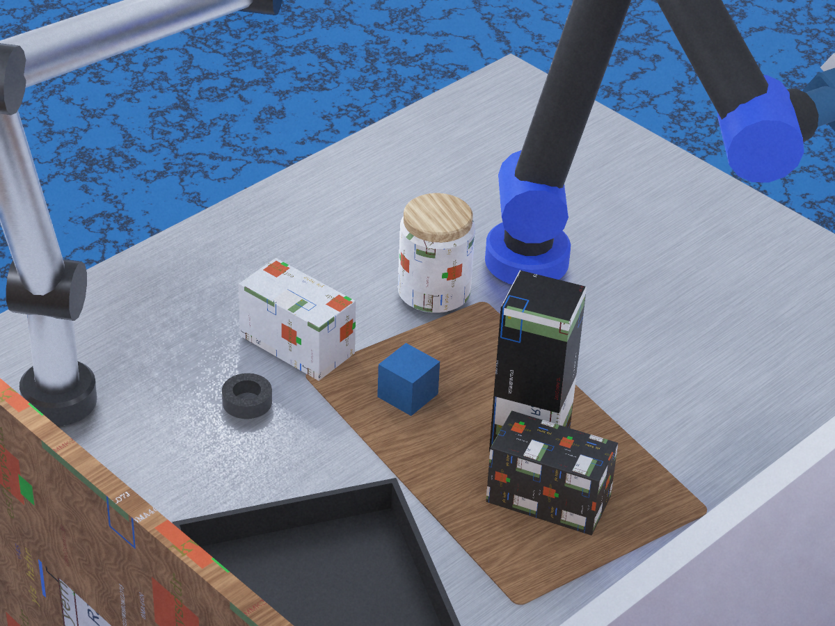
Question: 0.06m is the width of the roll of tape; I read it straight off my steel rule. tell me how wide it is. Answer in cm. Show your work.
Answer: Physical size = 6.0 cm (as stated)
No estimate is needed, so the answer is 6.0 cm.
